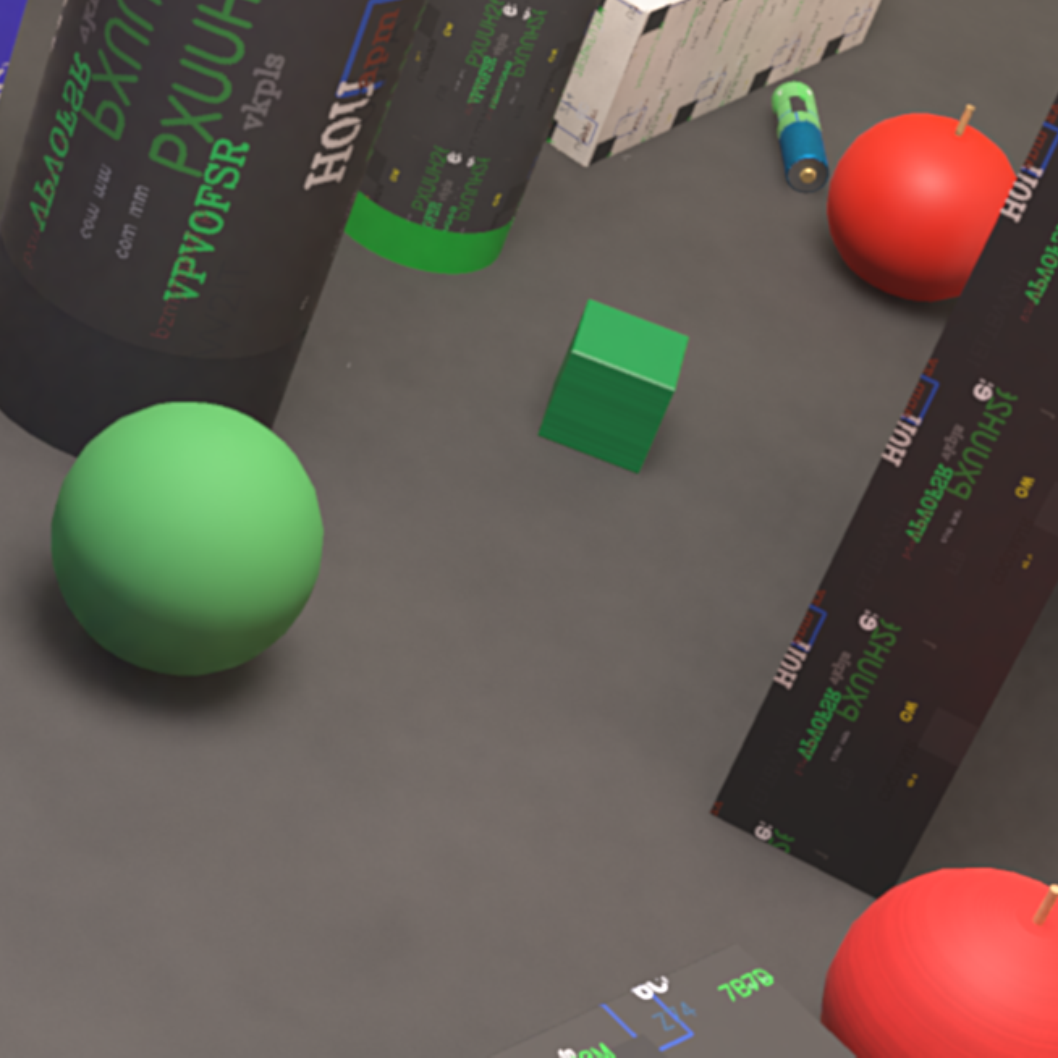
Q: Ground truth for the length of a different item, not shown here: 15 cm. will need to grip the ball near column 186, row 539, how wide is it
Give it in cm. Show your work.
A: Distance from the camera ≈ 86.0 cm
Edges: (75, 465), (299, 614)
Span in the image = √((299 − 75)² + (614 − 465)²) = 269 px
Focal length ≈ 3580 px
Actual span = distance from the camera × span in the image ÷ focal length = 86.0 × 269 ÷ 3580 = 6.5 cm
